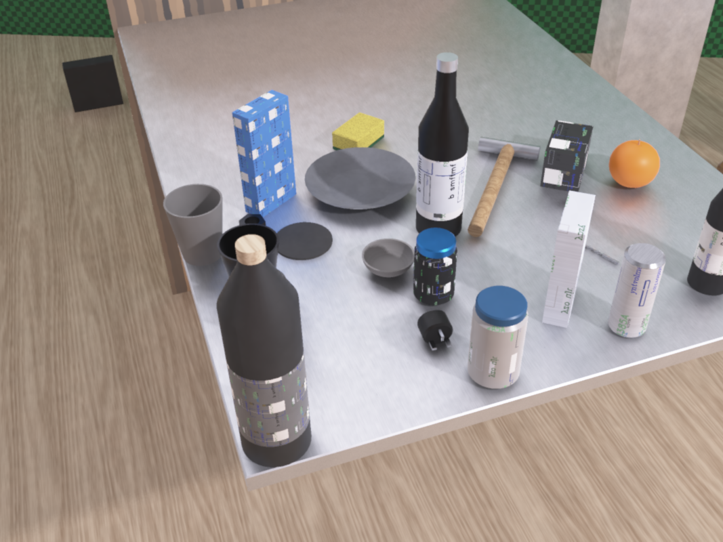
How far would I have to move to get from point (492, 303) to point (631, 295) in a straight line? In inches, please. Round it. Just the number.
8
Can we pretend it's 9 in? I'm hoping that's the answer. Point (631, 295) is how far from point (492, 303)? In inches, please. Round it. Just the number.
8
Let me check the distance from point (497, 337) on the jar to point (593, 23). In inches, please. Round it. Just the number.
119
